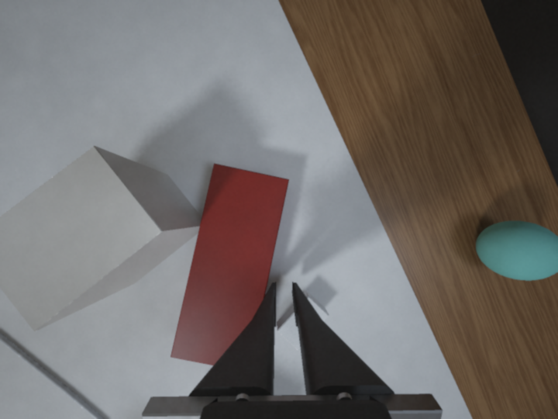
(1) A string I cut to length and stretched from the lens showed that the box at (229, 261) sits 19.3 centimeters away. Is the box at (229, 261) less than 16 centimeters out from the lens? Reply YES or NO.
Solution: NO
